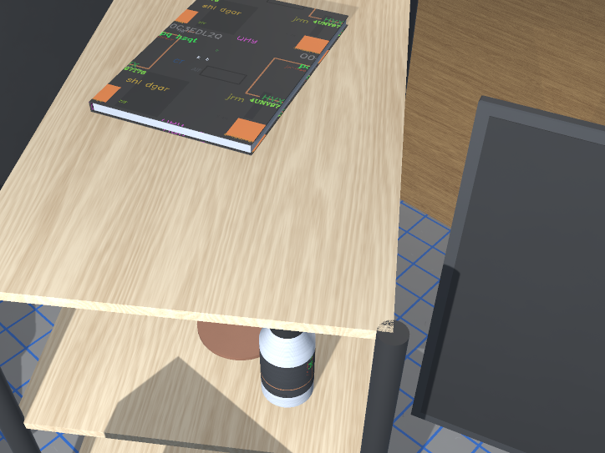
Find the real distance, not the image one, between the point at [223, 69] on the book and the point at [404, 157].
63.2in
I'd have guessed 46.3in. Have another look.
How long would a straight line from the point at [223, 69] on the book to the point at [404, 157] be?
63.2in
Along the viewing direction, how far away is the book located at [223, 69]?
27.7in
